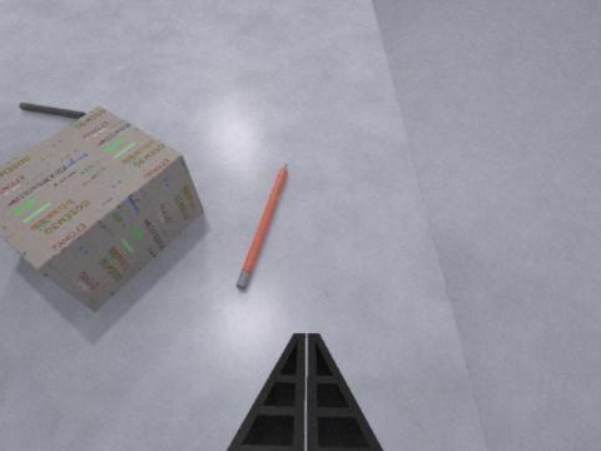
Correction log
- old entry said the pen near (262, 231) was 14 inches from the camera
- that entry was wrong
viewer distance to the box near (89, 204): 9.9 inches
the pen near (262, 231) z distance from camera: 12.7 inches
